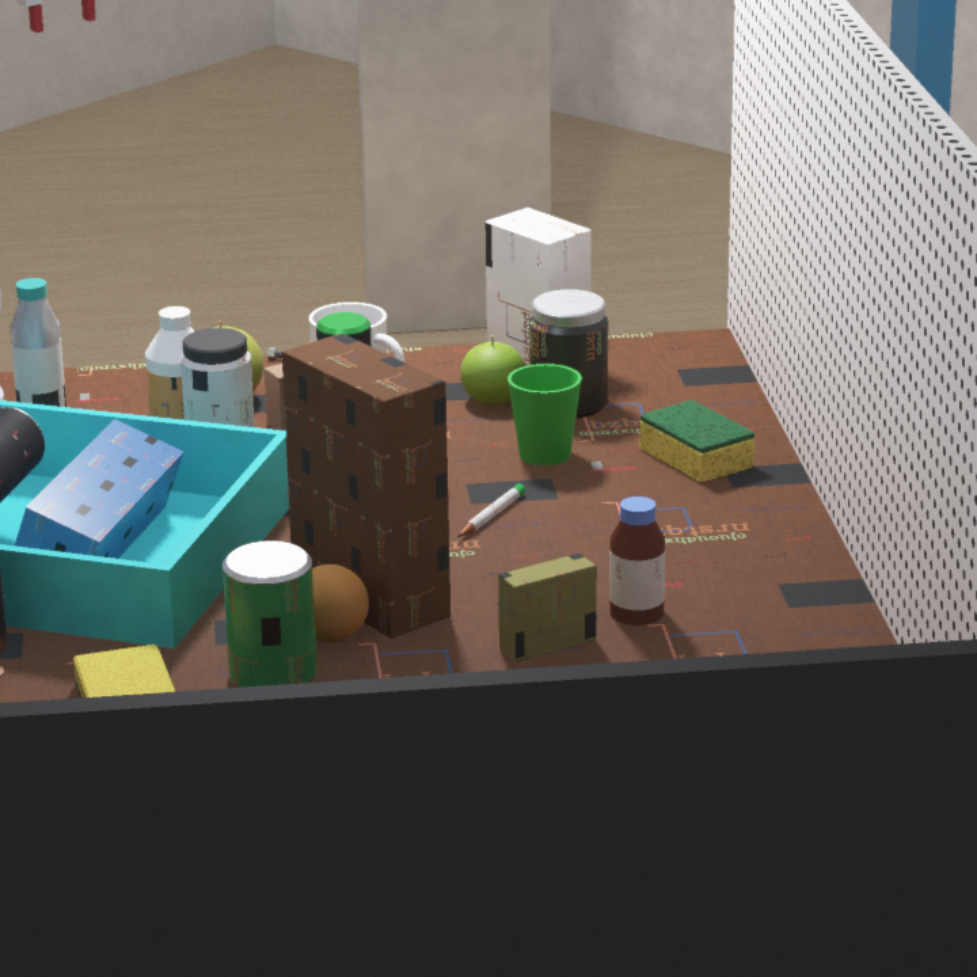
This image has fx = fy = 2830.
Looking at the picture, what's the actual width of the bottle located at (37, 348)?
I'd say 5 centimeters.
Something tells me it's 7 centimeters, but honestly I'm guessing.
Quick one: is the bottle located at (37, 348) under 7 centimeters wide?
Yep.
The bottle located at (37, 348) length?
around 13 centimeters
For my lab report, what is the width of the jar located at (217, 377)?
7 centimeters or so.
